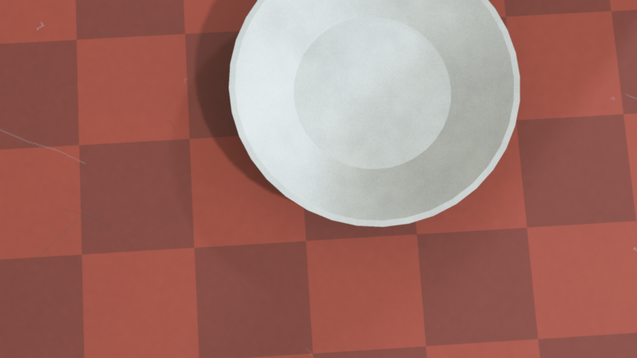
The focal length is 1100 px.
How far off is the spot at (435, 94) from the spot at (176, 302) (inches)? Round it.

7 in.

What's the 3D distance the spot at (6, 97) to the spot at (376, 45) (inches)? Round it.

7 in.

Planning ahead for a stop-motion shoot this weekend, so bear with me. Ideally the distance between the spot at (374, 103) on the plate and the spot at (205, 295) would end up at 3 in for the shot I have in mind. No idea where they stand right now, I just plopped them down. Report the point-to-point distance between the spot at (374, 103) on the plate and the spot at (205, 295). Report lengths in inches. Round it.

5 in.

